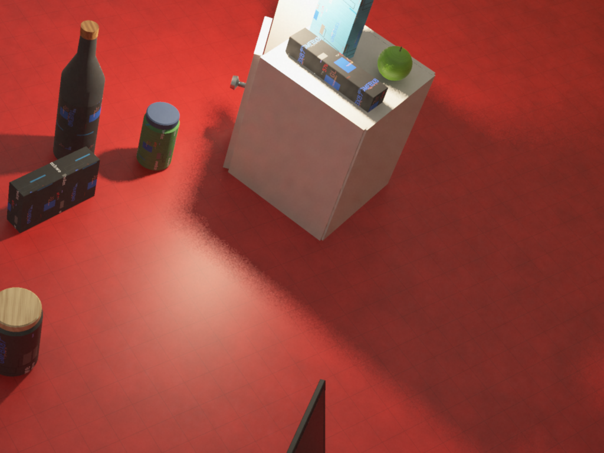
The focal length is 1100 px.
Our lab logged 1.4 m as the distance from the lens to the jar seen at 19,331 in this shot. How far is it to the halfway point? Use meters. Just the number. 0.7
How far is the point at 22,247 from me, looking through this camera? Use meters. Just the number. 1.62
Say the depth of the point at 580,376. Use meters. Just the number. 1.72
